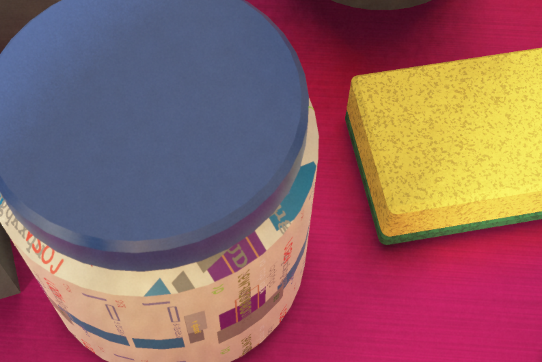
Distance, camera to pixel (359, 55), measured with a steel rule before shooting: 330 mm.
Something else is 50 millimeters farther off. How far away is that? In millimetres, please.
380 millimeters
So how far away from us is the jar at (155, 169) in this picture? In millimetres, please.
192 millimeters
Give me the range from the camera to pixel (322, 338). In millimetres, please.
273 millimeters
